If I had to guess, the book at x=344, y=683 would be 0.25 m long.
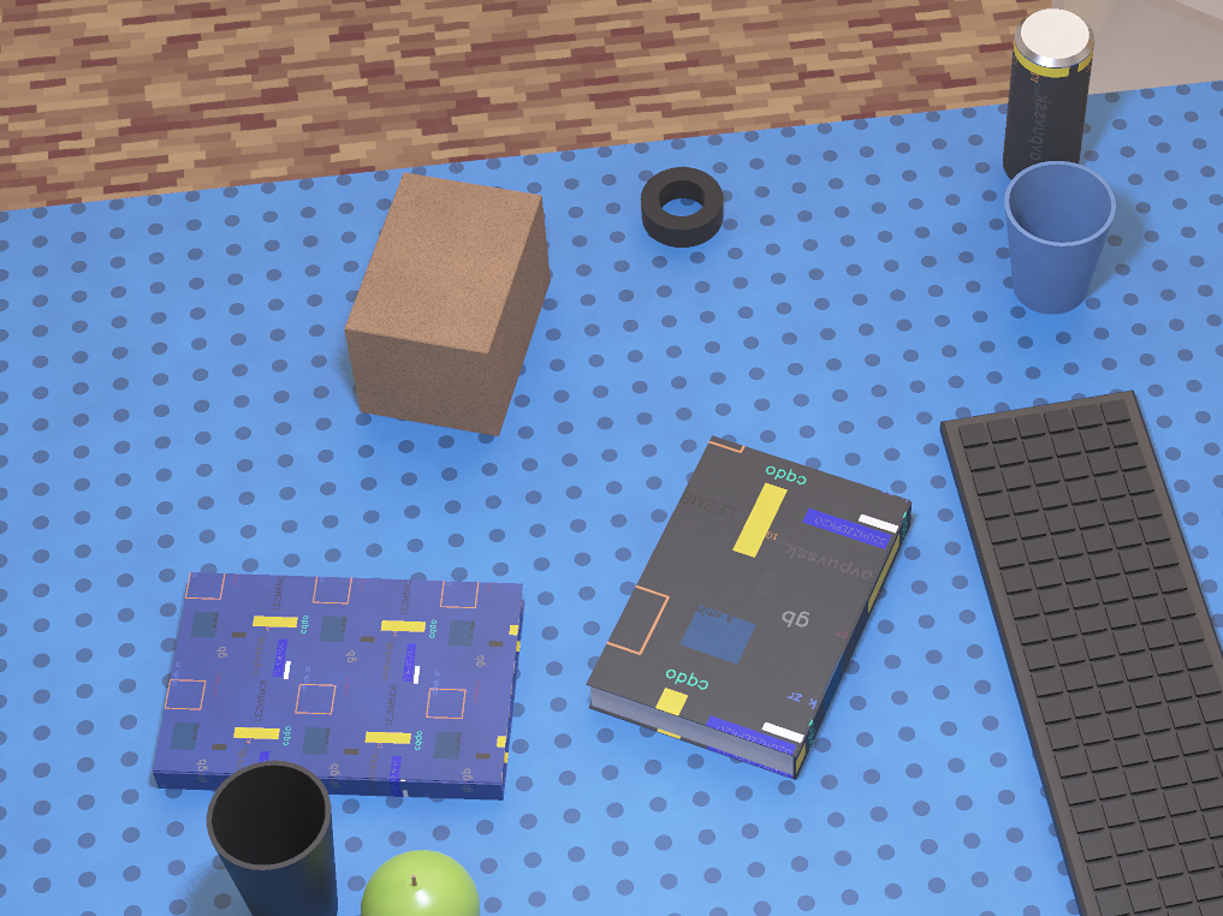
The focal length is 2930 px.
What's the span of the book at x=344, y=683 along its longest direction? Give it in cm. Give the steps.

Depth ≈ 176.8 cm
Endpoints: (169, 680), (514, 692)
Span in pixels = √((514 − 169)² + (692 − 680)²) = 345 px
True span = depth × span in pixels / focal length = 176.8 × 345 / 2930 = 20.8 cm
